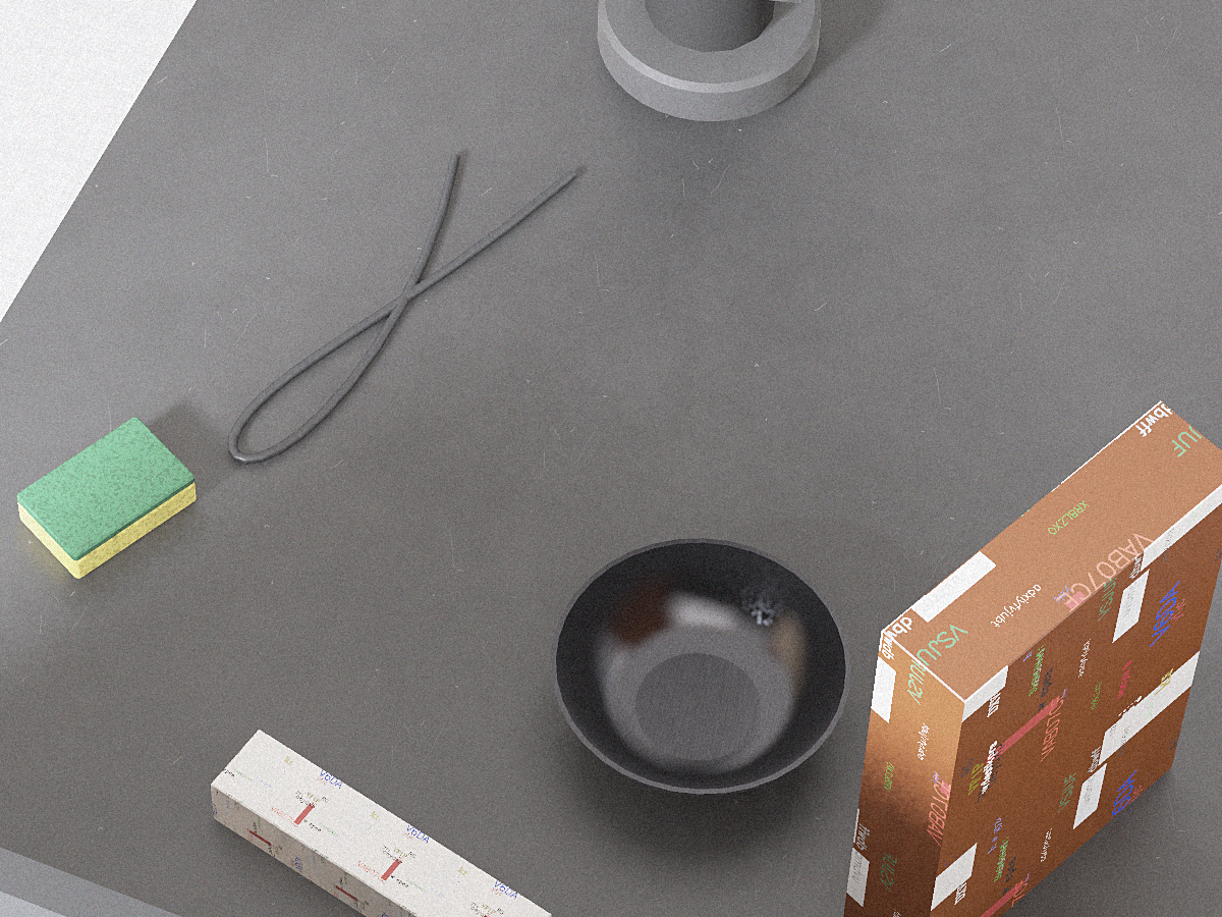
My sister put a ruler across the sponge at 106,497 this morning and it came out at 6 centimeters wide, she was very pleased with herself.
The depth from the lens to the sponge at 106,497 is 255 centimeters.
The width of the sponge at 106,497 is 6 centimeters.
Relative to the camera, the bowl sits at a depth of 252 centimeters.
